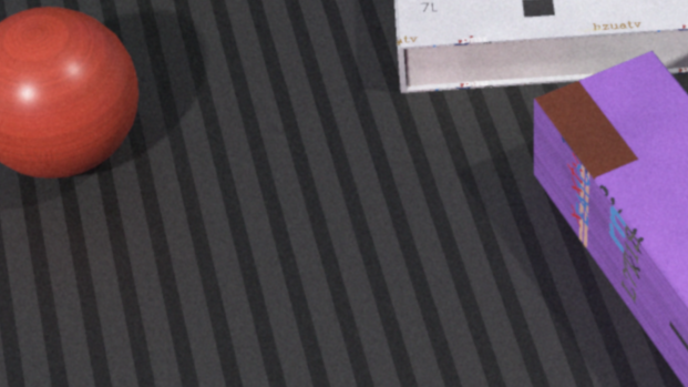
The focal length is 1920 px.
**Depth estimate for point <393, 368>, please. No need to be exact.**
60 cm.

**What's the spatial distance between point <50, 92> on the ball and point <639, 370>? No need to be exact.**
21 cm.

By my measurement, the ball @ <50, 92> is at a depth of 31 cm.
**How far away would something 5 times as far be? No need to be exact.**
155 cm.

